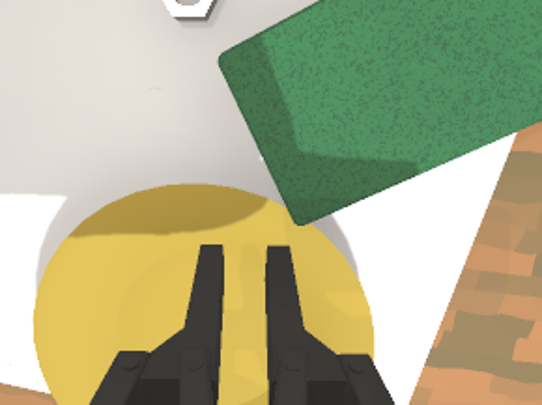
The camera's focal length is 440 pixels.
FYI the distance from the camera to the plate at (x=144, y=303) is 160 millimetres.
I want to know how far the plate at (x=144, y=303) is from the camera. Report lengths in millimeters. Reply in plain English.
In camera coordinates, the plate at (x=144, y=303) has a depth of 160 millimetres.
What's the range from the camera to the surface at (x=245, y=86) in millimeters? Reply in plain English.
The distance between the lens and the surface at (x=245, y=86) is 113 millimetres.
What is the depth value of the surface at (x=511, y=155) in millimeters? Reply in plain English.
Along the camera's viewing axis, the surface at (x=511, y=155) is 151 millimetres out.
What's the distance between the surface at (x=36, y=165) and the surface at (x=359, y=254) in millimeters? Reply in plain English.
The segment joining the surface at (x=36, y=165) and the surface at (x=359, y=254) has a length of 119 millimetres.
